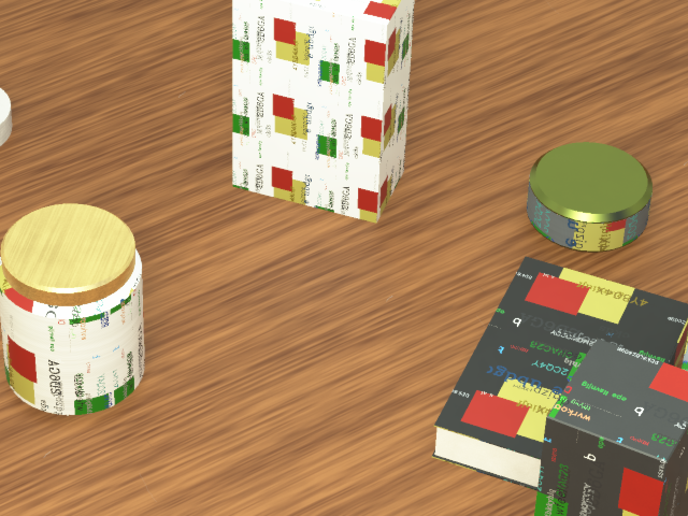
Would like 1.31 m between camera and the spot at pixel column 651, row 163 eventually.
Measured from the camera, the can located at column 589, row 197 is 1.67 m away.
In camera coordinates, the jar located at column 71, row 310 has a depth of 1.49 m.
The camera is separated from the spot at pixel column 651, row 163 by 1.75 m.
